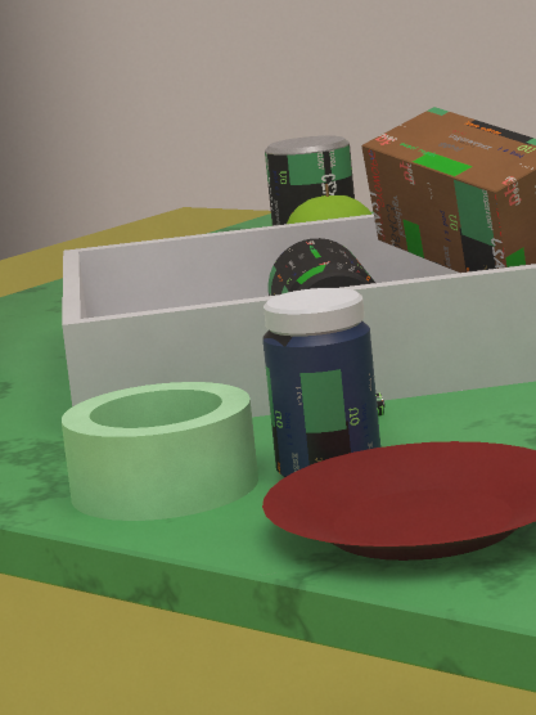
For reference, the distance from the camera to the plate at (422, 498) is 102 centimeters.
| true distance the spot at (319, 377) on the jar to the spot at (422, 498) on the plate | 9 centimeters. |
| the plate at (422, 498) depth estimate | 102 centimeters. |
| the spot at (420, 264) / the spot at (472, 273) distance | 24 centimeters. |
